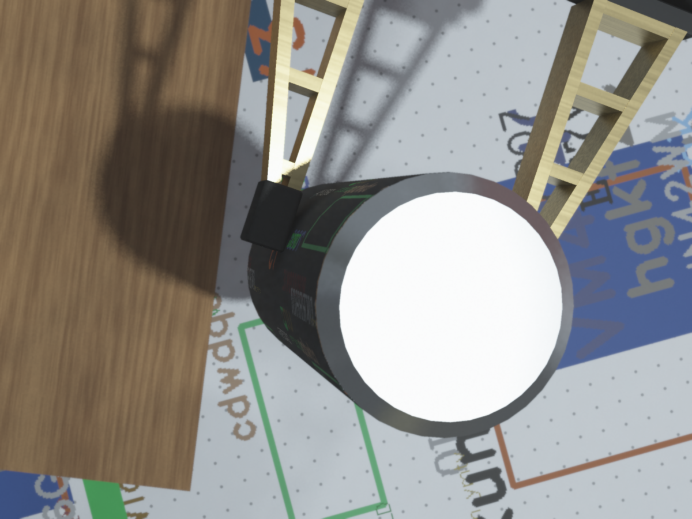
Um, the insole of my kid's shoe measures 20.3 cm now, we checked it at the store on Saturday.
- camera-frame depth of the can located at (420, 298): 23.6 cm
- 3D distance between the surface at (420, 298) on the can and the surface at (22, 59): 31.7 cm
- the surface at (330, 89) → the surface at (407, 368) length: 8.4 cm
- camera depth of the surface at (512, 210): 23.8 cm
